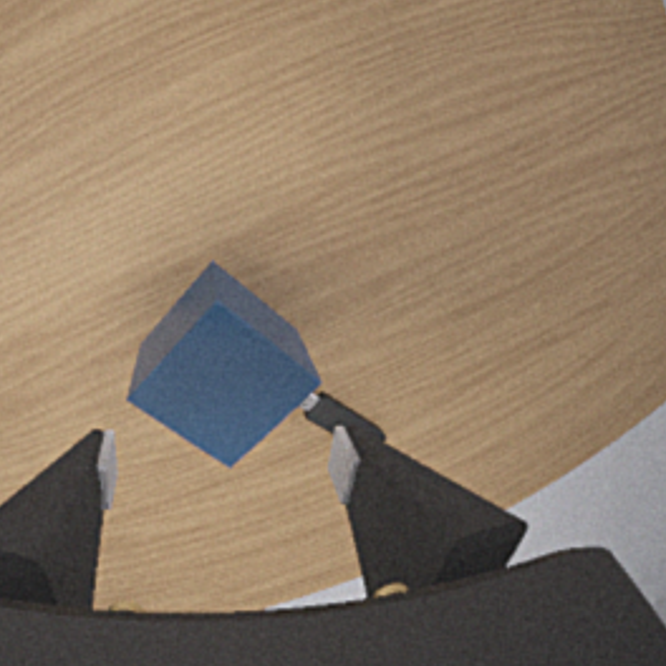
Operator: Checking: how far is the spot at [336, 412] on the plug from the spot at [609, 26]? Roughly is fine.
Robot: 23 cm.
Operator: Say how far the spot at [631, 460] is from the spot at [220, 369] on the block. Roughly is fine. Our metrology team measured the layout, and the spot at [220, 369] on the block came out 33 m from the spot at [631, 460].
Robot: That 33 m doesn't fit this picture. I'd estimate 33 cm.
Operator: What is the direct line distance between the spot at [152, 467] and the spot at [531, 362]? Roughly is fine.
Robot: 19 cm.
